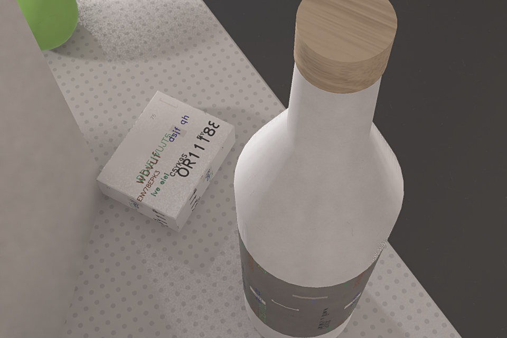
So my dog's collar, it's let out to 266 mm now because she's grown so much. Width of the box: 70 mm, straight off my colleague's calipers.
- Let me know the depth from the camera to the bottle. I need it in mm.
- 259 mm
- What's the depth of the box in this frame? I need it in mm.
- 492 mm
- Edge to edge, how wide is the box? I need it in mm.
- 70 mm
